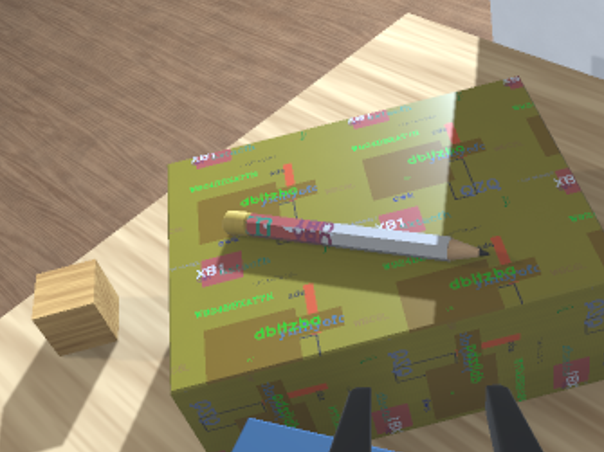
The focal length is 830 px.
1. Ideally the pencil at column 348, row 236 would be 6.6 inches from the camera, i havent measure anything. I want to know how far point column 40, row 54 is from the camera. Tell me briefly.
The distance from the camera to point column 40, row 54 is 82.8 inches.
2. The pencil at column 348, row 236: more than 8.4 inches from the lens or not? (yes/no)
Yes.
